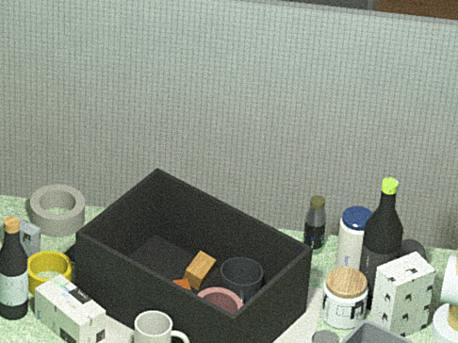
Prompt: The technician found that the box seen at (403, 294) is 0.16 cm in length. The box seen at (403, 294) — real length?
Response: About 0.16 m, going by the photo. Is 0.16 cm a typo?

